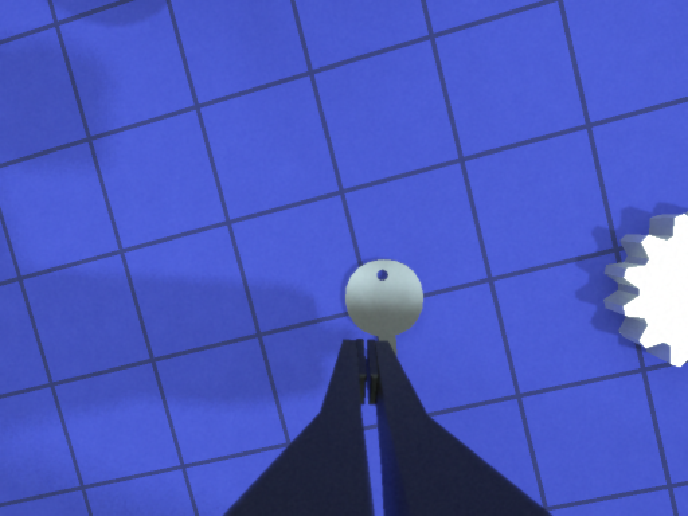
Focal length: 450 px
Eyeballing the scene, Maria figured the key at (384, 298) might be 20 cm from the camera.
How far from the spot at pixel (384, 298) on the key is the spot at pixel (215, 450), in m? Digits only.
0.088
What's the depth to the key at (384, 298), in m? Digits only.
0.159
